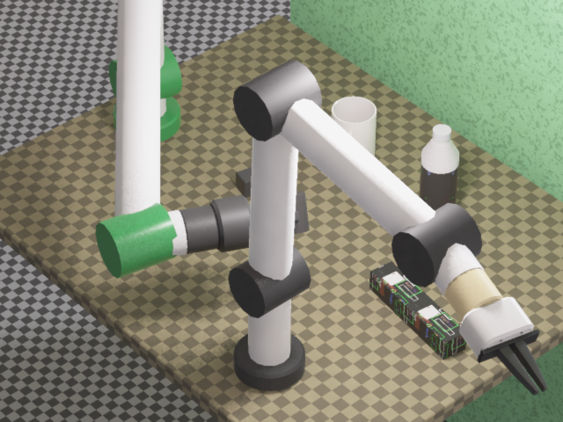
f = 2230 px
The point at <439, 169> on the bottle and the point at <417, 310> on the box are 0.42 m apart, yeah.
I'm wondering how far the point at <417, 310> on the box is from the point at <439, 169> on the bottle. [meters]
0.42 m
